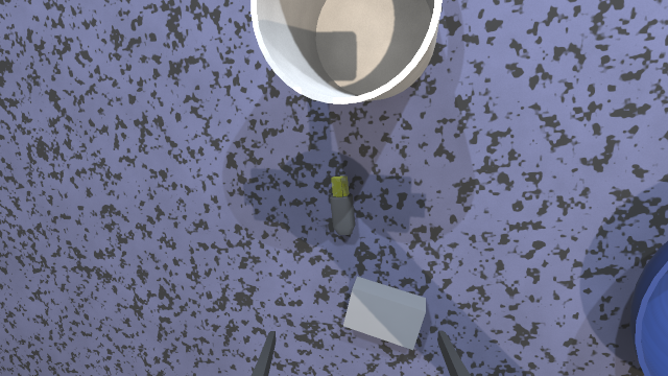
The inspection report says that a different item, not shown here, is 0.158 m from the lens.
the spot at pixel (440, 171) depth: 0.268 m
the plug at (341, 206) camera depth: 0.279 m
